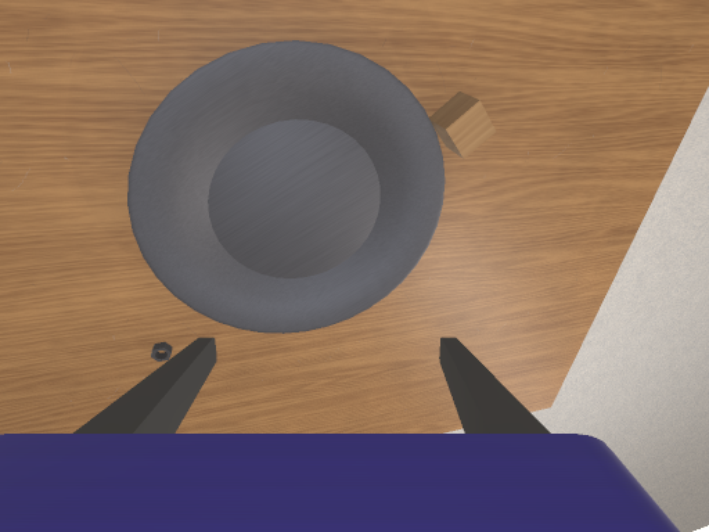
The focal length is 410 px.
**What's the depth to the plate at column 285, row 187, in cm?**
32.8 cm

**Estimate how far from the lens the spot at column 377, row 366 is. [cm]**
48.8 cm

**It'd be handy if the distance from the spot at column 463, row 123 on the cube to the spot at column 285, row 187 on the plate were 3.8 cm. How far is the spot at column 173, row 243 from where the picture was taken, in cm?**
31.8 cm

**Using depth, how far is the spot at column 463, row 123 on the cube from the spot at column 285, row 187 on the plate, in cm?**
14.6 cm

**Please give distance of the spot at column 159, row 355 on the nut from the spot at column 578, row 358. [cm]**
185.6 cm

